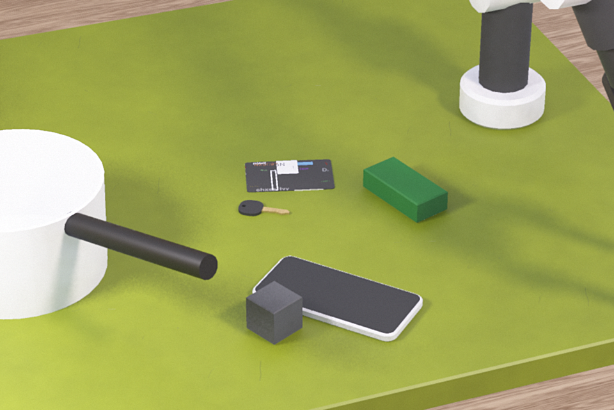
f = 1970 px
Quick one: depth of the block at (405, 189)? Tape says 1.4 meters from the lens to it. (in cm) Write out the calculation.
Depth ≈ 140.0 cm, as given
So the depth is 140.0 cm.
